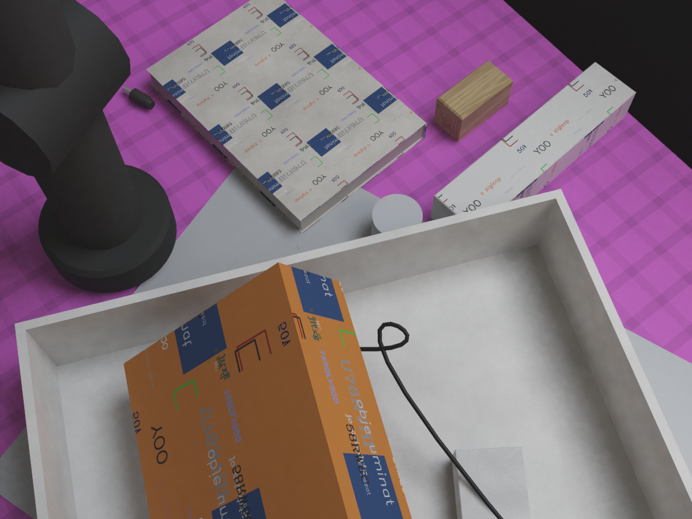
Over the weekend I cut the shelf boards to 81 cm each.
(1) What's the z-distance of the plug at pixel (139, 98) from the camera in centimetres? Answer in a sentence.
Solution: That's 77.7 cm.
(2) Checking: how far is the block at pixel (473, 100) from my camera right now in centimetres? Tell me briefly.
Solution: Somewhere near 74.6 cm.
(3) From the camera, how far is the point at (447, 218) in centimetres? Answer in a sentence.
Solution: Its depth is about 64.7 cm.
